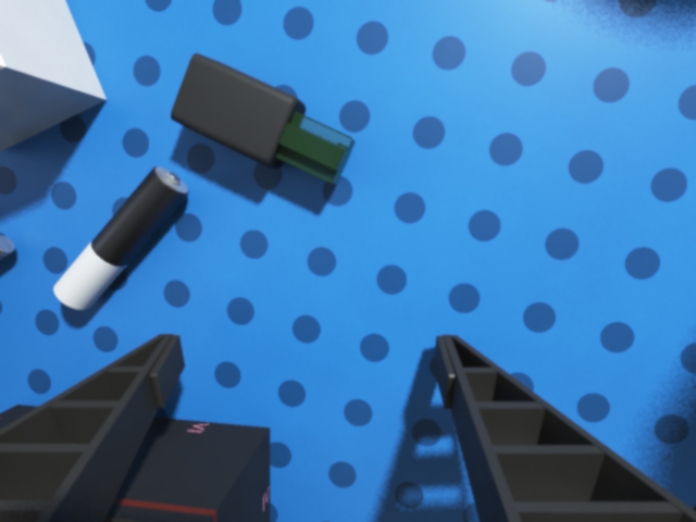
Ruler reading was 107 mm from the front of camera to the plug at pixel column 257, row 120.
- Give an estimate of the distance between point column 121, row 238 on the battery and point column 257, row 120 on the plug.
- 47 mm
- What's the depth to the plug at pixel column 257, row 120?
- 107 mm
